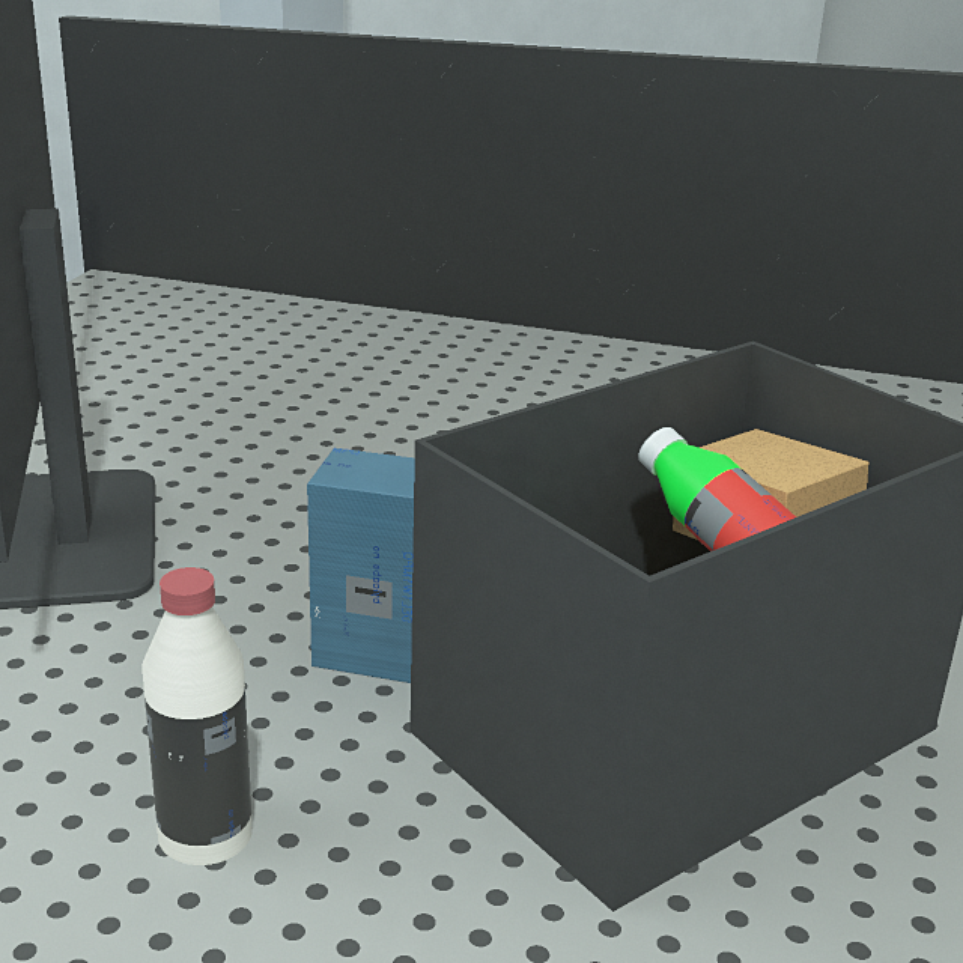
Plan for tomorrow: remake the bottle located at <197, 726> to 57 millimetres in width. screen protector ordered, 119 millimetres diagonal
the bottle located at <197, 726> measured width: 55 millimetres
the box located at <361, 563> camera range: 924 millimetres
